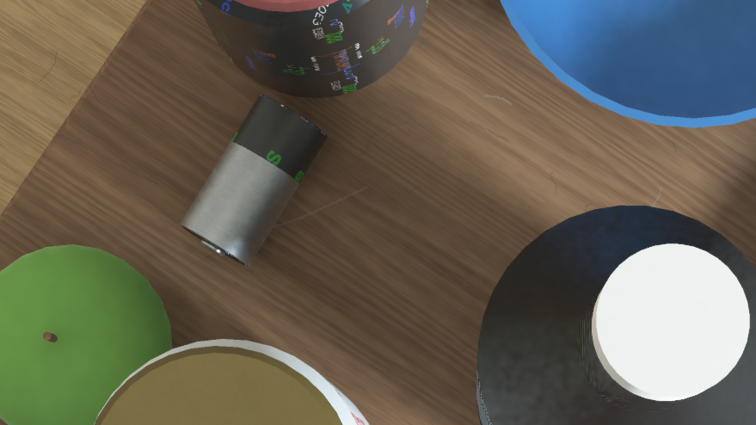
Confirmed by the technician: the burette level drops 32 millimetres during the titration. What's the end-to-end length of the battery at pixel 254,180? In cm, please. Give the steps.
Distance from the camera ~ 71.3 cm
Endpoints: (211, 250), (295, 113)
Size in the image = sqrt((295 - 211)**2 + (250 - 113)**2) = 161 px
Focal length ~ 2230 px
Physical size = distance from the camera * size in the image / focal length = 71.3 * 161 / 2230 = 5.1 cm
